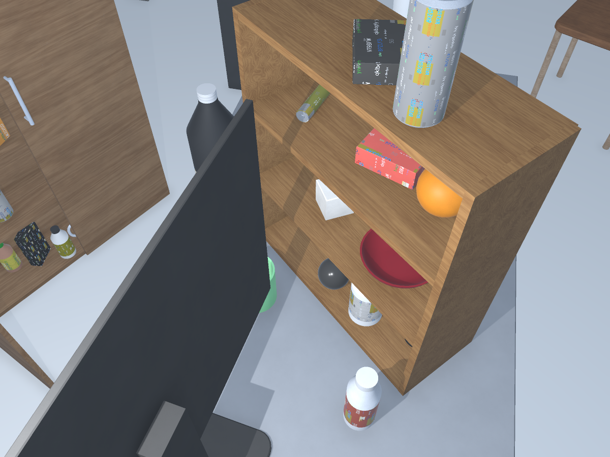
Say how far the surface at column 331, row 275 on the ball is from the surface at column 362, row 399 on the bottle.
24.1 centimeters
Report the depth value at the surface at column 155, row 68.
279.5 centimeters
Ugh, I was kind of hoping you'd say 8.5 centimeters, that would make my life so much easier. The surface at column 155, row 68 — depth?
279.5 centimeters
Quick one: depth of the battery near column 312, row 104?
77.3 centimeters
